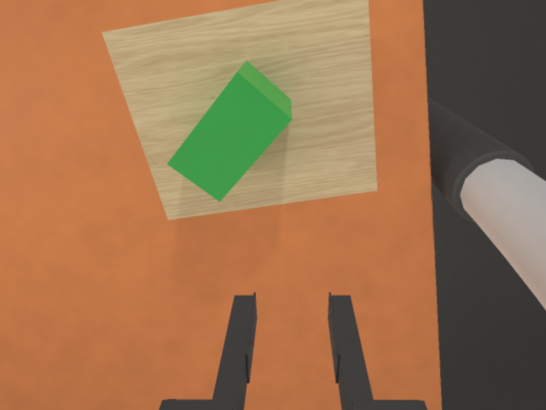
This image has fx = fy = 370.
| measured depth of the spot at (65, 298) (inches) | 20.5 |
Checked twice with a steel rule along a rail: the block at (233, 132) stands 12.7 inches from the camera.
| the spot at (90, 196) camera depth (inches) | 17.6 |
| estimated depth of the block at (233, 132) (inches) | 12.7 |
